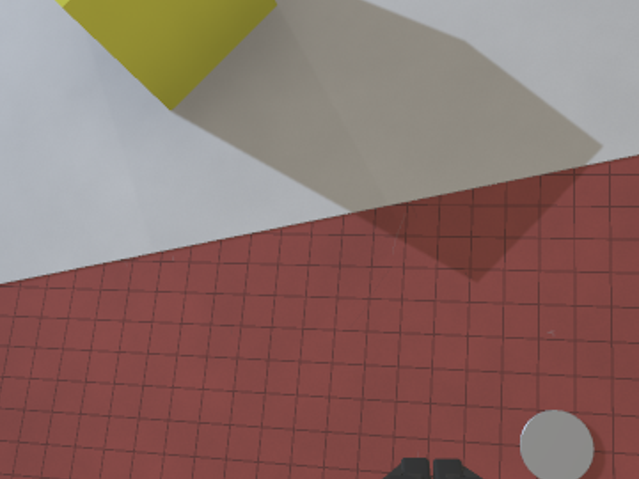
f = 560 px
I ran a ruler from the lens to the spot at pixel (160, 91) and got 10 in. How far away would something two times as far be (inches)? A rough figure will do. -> 20 in.
